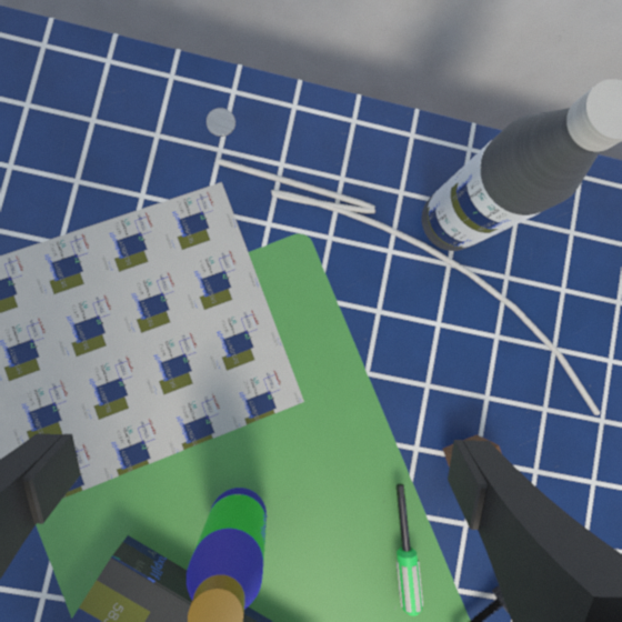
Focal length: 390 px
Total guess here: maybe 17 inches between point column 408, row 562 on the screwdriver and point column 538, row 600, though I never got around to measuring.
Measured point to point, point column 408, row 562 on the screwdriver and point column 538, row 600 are 12.2 inches apart.
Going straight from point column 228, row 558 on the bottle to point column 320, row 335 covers 7.1 inches.
